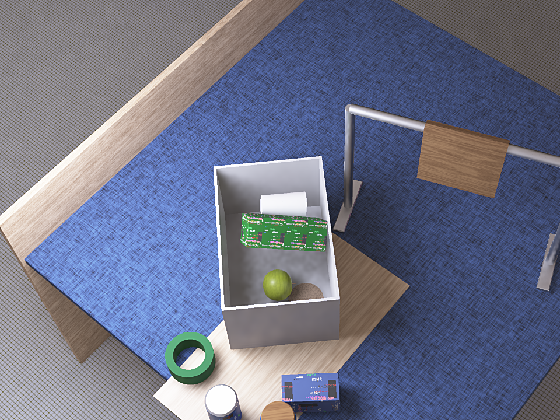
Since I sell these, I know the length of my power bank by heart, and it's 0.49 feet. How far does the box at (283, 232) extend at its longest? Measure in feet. 0.6 feet
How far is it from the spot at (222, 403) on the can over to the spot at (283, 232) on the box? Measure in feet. 1.3 feet
